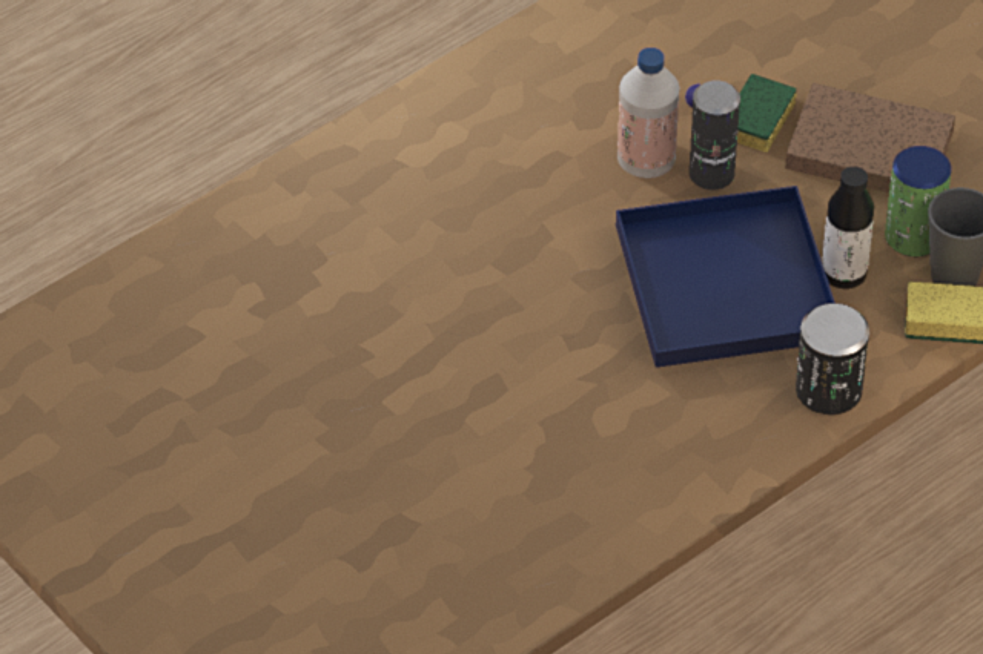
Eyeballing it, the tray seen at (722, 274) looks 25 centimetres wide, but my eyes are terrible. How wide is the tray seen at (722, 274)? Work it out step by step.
Distance from the camera ≈ 452.4 cm
Edges: (633, 289), (821, 262)
Span in pixels = √((821 - 633)² + (289 - 262)²) = 190 px
Focal length ≈ 4010 px
Physical span = distance from the camera × span in pixels / focal length = 452.4 × 190 / 4010 = 21.4 cm
